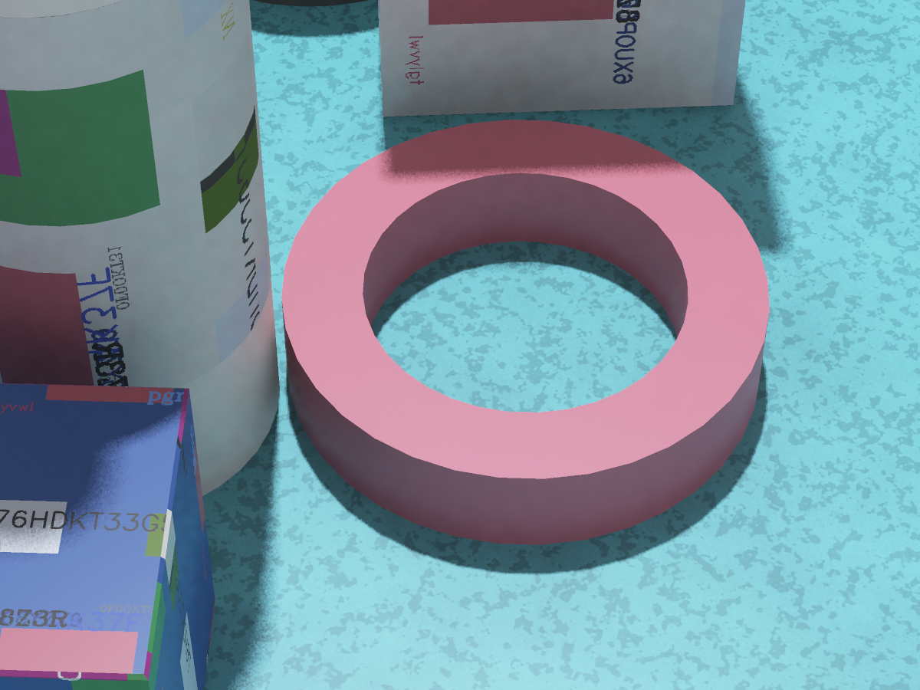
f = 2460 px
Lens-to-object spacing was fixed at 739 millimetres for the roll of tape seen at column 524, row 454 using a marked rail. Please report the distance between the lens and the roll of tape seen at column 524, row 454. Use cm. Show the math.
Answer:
Distance ≈ 73.9 cm (from the question)
No estimate is needed, so the answer is 73.9 cm.
